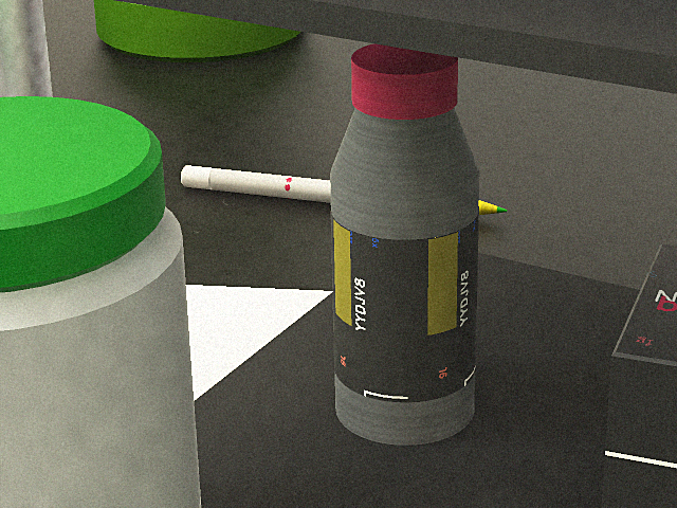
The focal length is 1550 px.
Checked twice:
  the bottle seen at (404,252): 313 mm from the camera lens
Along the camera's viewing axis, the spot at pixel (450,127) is 311 mm out.
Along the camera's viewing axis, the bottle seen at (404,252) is 313 mm out.
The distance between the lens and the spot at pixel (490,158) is 492 mm.
